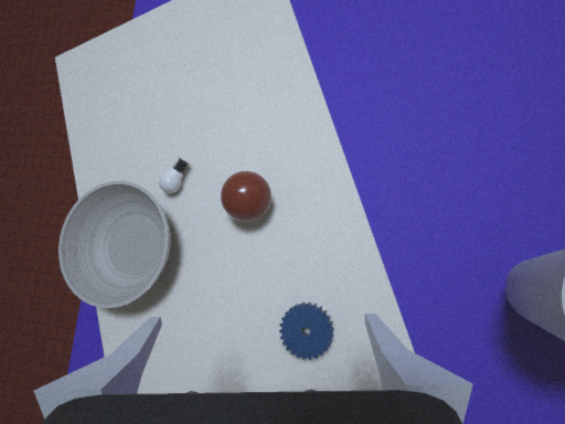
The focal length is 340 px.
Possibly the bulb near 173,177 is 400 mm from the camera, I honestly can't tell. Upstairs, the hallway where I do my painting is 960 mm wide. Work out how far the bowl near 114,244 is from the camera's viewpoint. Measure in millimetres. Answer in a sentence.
The distance from the camera to the bowl near 114,244 is 333 mm.

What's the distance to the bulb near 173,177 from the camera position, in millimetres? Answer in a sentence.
The distance from the camera to the bulb near 173,177 is 315 mm.

